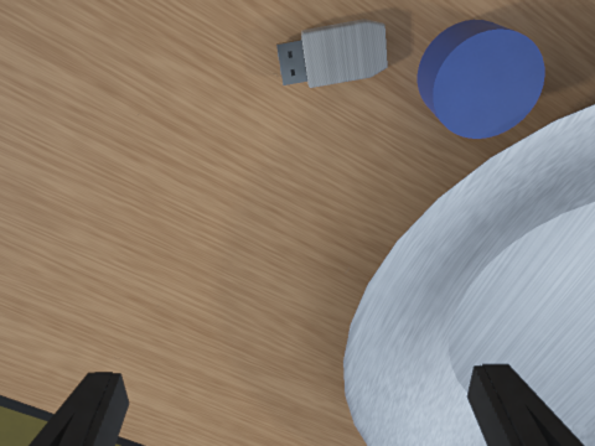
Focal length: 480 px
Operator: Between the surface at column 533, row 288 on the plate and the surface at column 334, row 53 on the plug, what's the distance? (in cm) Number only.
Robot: 14.1
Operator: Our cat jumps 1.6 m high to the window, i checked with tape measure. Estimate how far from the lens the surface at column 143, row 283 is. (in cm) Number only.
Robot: 22
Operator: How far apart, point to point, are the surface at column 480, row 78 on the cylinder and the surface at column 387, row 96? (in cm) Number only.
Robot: 3.4
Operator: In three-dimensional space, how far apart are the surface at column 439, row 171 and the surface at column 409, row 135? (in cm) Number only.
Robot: 2.1
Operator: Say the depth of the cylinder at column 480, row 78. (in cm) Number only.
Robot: 15.5
